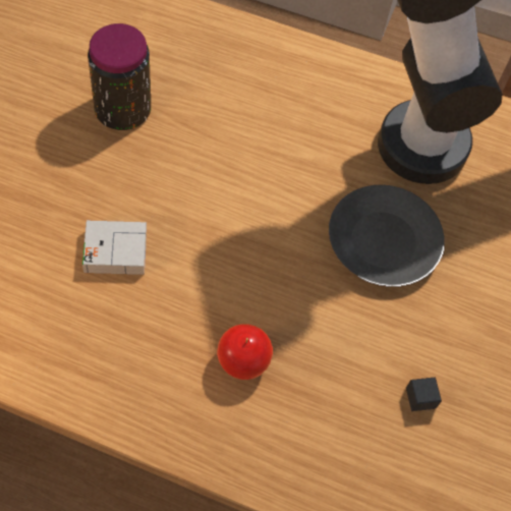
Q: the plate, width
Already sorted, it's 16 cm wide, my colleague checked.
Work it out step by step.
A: Actual size = 16.0 cm (as stated)
No estimate is needed, so the answer is 16.0 cm.
